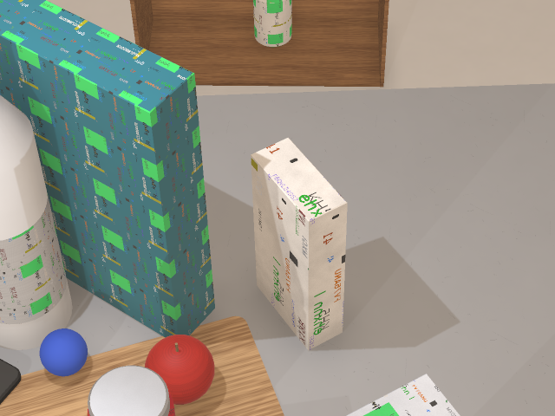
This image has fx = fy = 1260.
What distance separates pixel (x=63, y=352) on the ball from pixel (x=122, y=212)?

5.7 inches

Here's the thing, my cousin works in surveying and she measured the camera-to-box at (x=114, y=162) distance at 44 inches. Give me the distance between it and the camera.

44 inches

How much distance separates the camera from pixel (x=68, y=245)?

50.5 inches

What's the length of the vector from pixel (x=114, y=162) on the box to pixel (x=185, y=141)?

2.7 inches

